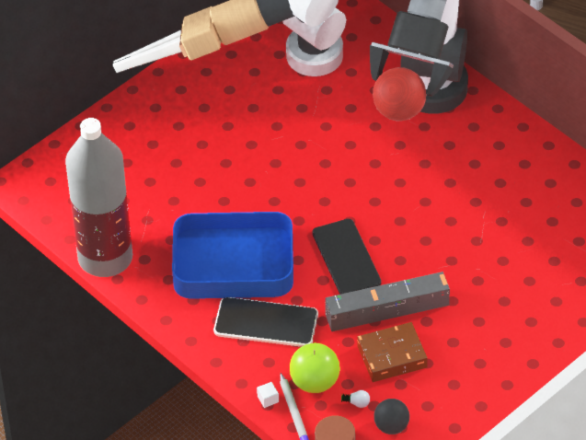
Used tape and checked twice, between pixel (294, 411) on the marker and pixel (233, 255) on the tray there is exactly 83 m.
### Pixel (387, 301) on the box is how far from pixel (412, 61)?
0.46 m

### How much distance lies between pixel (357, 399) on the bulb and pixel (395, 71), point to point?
0.5 m

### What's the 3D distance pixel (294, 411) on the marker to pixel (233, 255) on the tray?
I think there's been a mix-up: it looks like 0.33 m, not 83 m.

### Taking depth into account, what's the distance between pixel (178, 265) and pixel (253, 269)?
0.12 m

